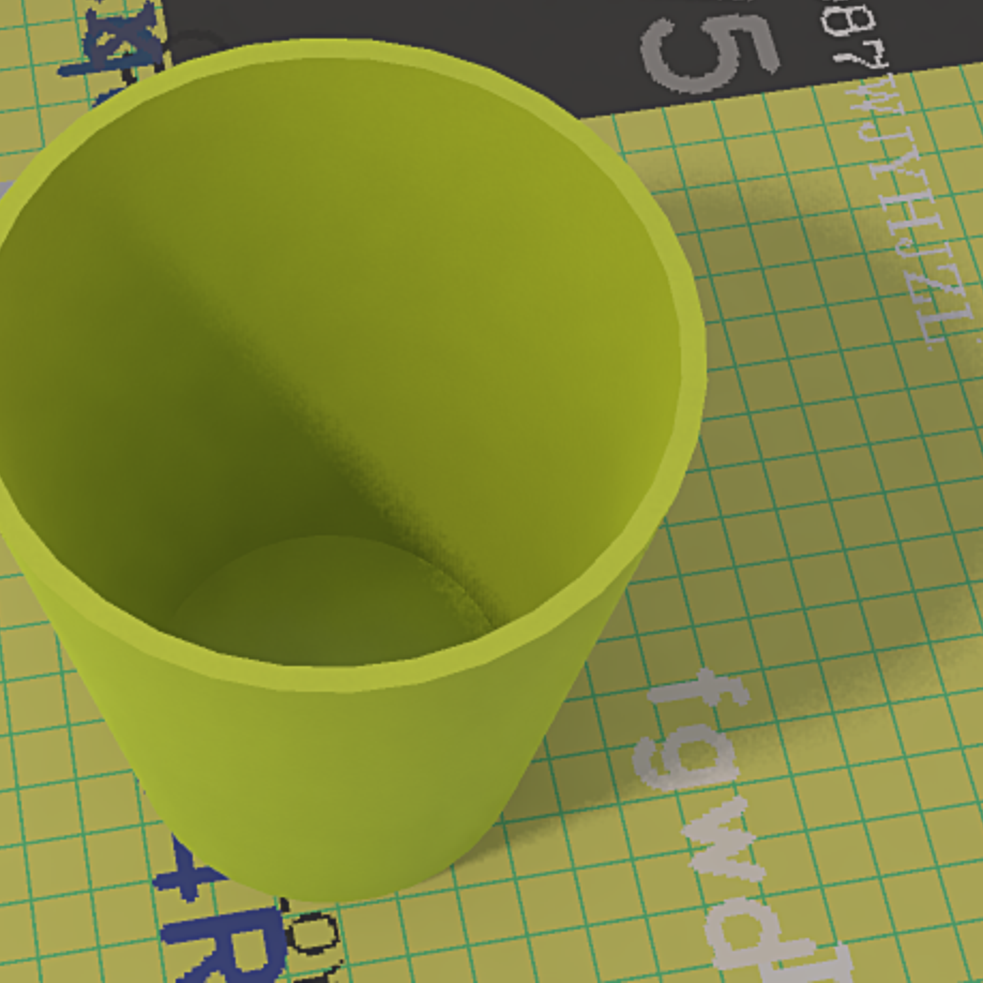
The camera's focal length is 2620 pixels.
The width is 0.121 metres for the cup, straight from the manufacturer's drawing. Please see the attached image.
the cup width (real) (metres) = 0.121
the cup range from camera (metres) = 0.548
